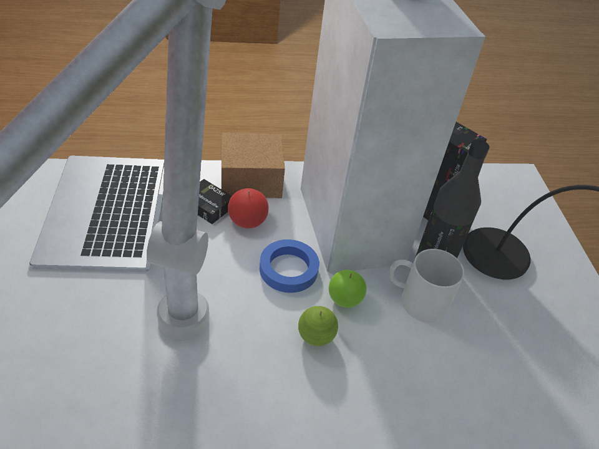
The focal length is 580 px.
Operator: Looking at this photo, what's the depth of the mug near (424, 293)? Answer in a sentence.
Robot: It's roughly 101.6cm from the lens.
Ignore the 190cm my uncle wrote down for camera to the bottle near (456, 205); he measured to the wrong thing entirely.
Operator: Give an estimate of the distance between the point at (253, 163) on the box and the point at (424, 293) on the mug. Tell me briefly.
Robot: About 44cm apart.
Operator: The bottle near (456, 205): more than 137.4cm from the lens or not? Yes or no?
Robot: no
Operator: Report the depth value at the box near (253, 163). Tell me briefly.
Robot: Estimated at 120.1cm.
